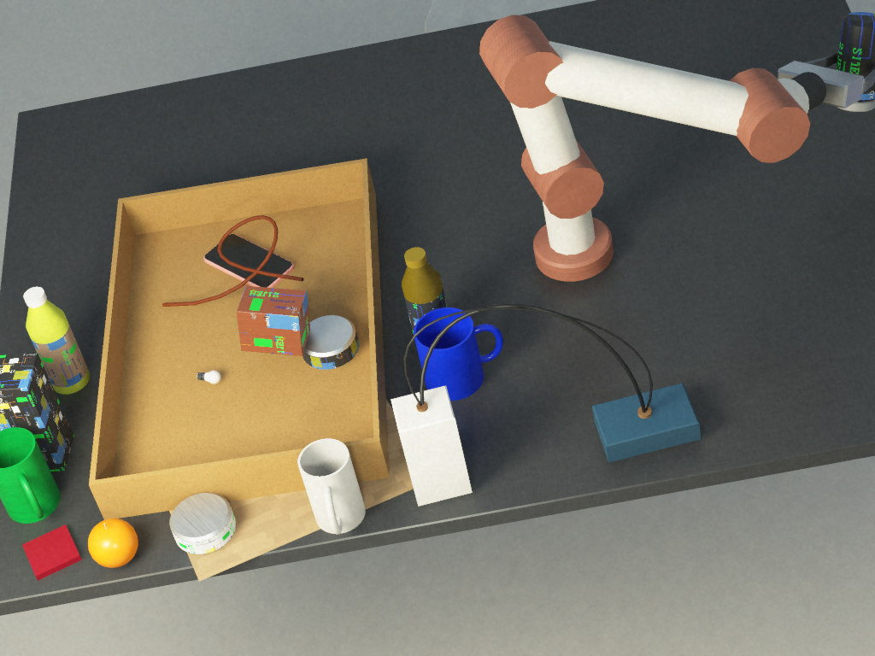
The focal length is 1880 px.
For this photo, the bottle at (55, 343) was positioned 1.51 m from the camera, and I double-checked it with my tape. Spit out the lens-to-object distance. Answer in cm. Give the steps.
Depth = 151.0 cm (from the question)
There's nothing to calculate: the depth is 151.0 cm.
